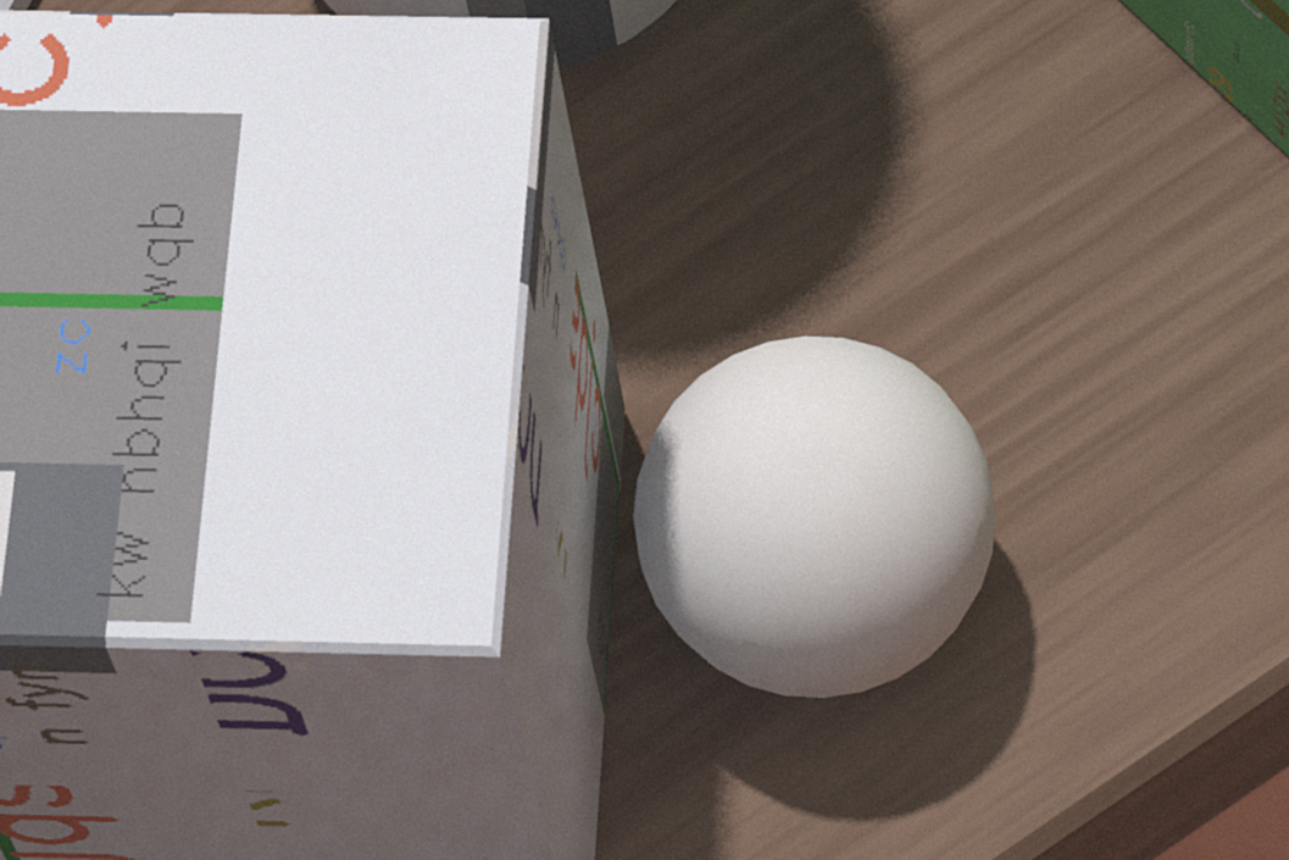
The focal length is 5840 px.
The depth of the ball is 62 cm.
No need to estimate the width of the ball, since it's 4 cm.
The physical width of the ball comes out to 4 cm.
